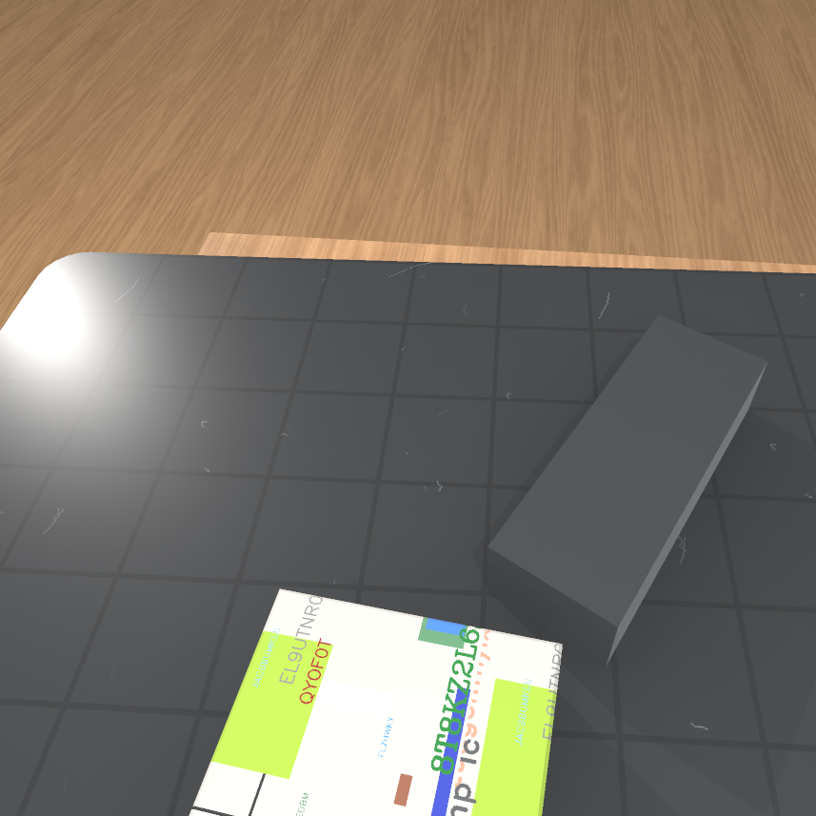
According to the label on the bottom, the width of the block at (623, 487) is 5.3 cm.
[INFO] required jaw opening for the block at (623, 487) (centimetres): 5.3
